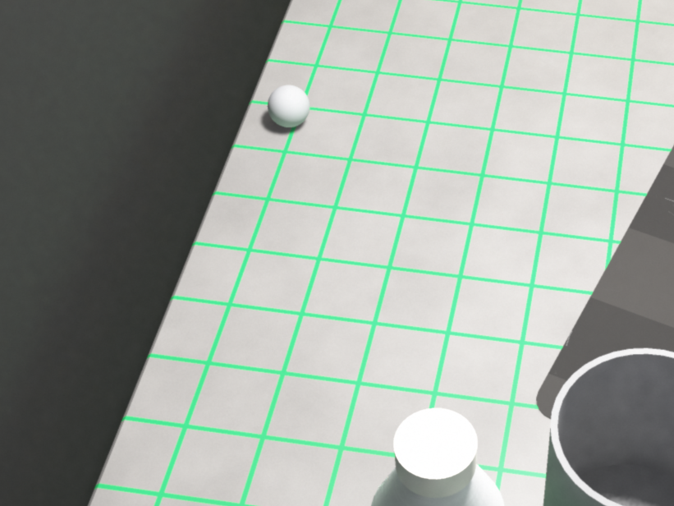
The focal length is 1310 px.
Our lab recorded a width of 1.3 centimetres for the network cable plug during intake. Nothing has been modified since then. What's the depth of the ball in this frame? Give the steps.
Real span ~ 2.5 cm
Edge pixels: (268, 106), (309, 106)
Span in pixels = 309 - 268 = 41 px
Distance = focal length * real span / span in pixels = 1310 * 2.5 / 41 = 79.9 cm
